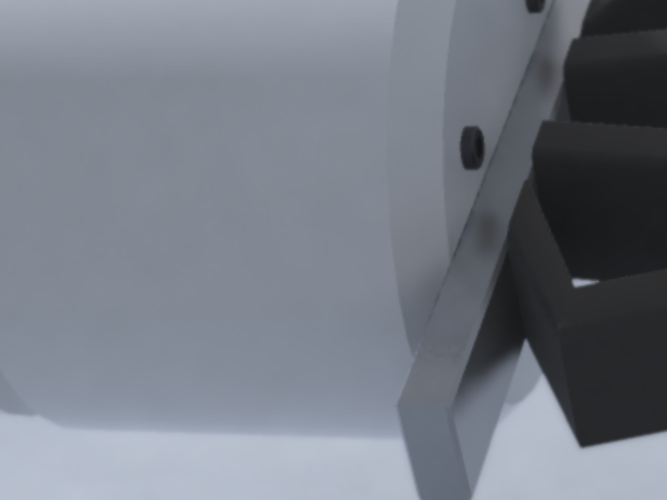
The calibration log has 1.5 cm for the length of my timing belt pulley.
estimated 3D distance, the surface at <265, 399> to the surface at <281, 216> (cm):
3
